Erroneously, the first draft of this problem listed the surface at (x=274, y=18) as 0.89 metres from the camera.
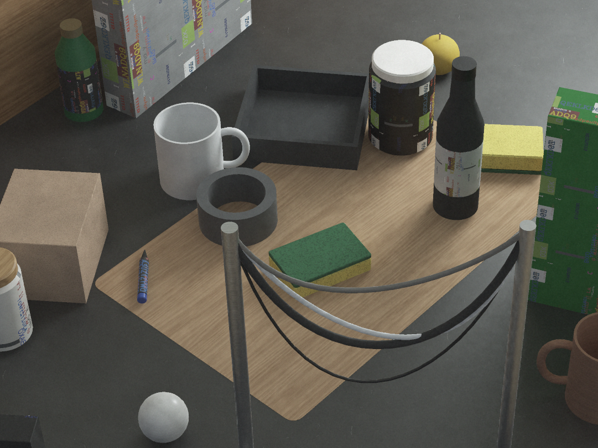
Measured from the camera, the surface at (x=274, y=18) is 2.27 metres away.
